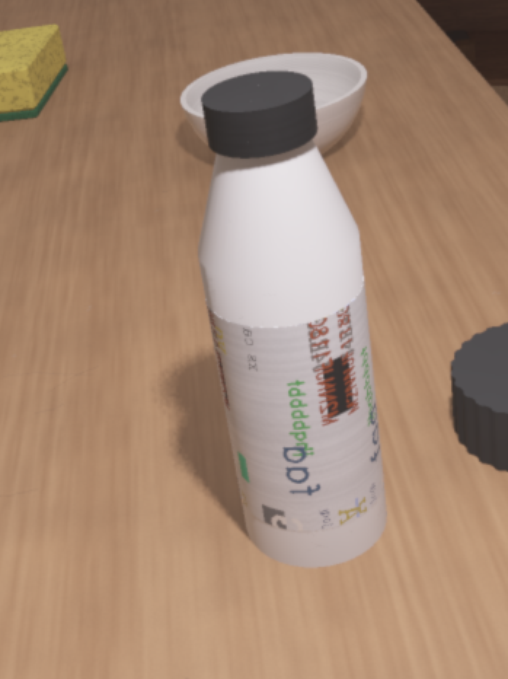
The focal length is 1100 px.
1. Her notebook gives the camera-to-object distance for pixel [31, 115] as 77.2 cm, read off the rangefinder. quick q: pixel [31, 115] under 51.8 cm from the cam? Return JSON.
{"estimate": false}
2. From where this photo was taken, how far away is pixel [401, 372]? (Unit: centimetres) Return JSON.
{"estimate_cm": 45.2}
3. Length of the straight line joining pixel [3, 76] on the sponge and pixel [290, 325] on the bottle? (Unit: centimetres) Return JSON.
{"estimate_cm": 51.1}
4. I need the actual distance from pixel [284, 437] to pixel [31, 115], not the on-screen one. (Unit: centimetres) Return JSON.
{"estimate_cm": 50.2}
